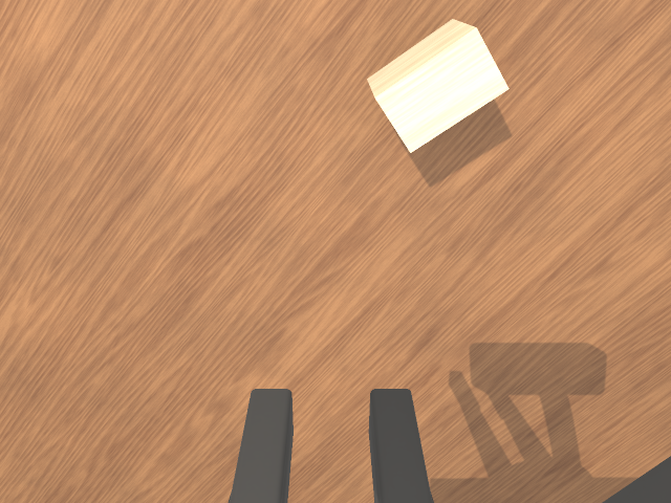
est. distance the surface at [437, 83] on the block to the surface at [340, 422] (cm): 22.9
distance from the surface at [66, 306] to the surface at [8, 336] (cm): 4.3
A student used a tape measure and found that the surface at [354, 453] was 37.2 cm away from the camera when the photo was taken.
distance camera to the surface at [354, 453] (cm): 37.2
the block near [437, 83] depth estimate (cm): 22.2
